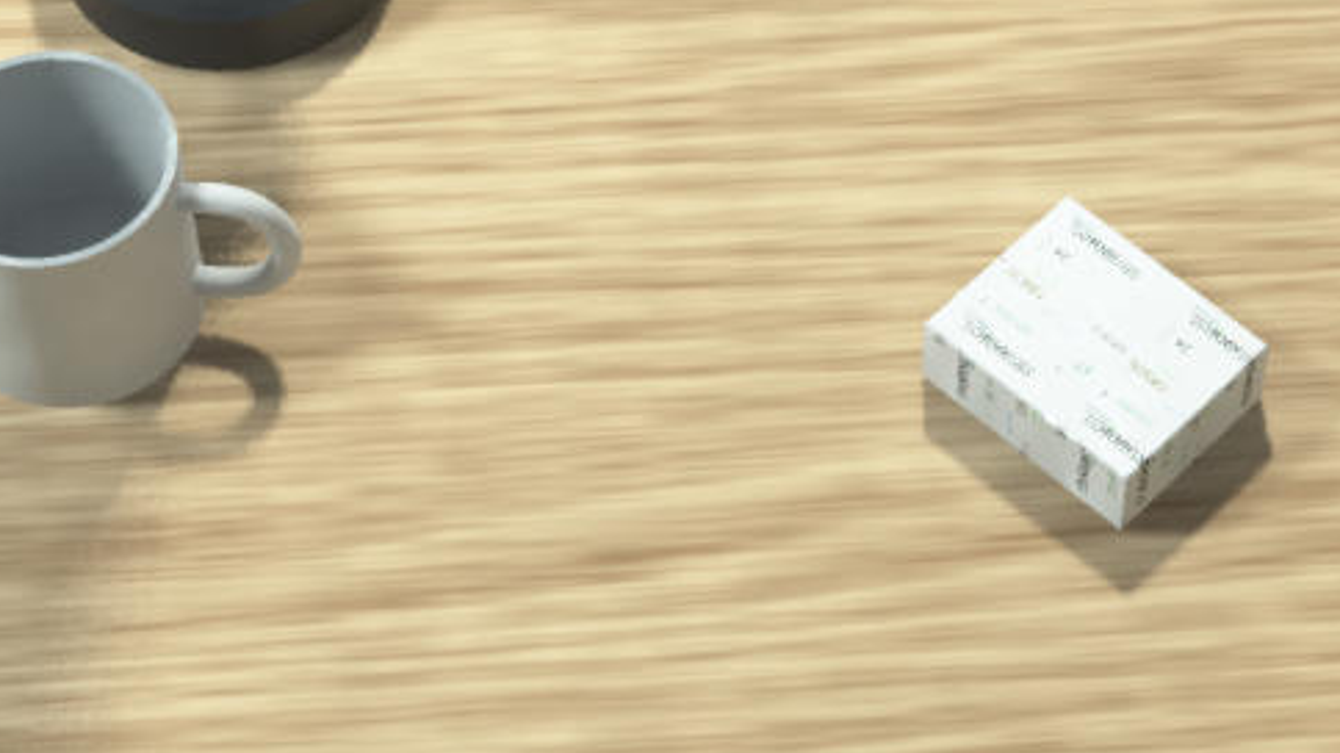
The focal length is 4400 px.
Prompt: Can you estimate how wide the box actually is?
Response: 0.09 m

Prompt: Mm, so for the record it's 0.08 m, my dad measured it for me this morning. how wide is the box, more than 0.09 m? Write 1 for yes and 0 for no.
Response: 0

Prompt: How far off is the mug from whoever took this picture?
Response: 1.29 m

